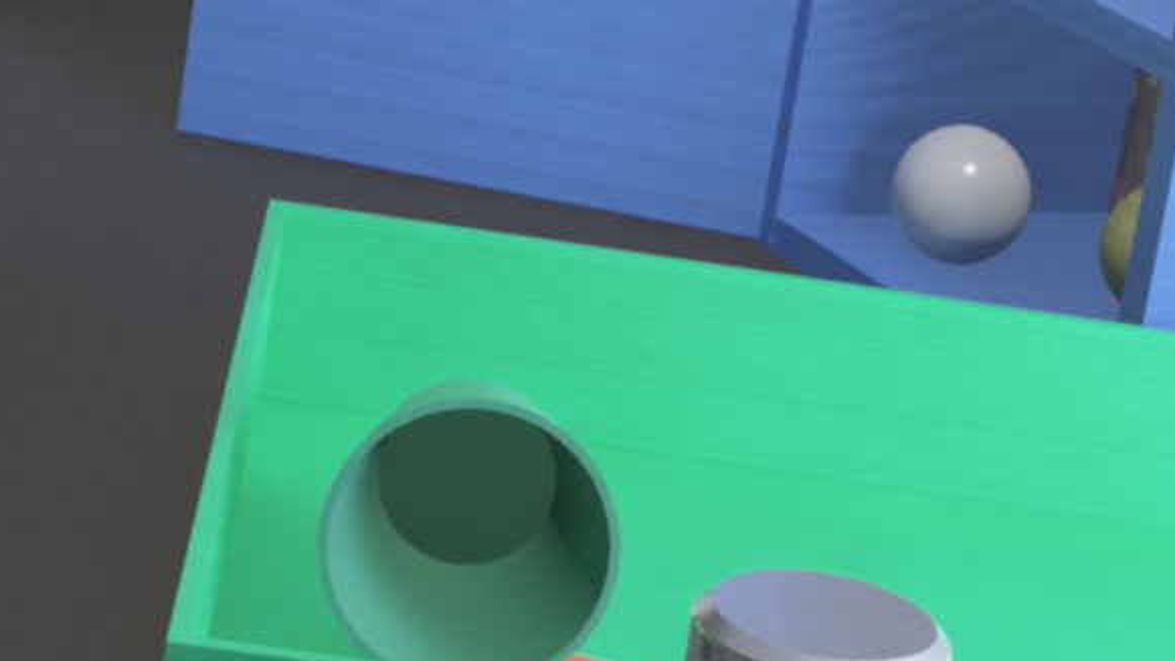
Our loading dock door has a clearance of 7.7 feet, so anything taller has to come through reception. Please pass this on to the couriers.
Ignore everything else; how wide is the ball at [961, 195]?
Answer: About 0.2 feet.
